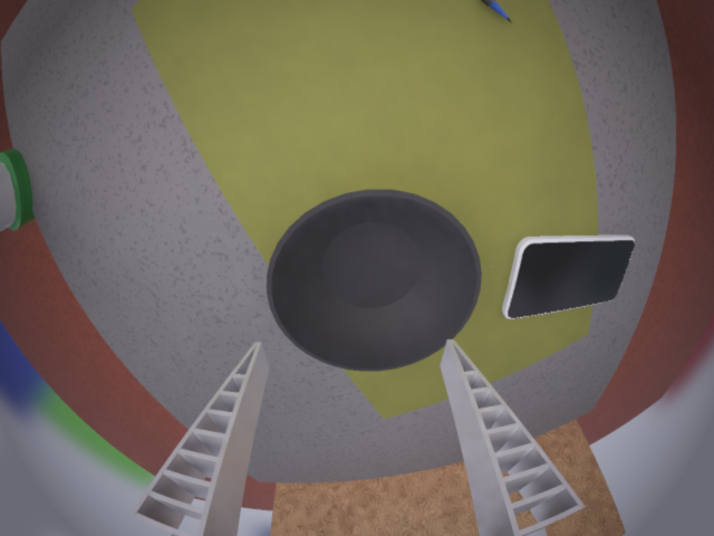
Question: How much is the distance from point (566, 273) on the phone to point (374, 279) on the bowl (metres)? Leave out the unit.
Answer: 0.16

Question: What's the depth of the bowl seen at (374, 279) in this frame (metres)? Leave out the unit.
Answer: 0.19

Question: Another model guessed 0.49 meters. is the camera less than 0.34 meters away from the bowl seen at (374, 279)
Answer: Yep

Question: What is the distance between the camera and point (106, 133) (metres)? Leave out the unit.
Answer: 0.13

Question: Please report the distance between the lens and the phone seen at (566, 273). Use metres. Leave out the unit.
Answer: 0.19

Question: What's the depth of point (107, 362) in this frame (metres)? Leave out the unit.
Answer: 1.43

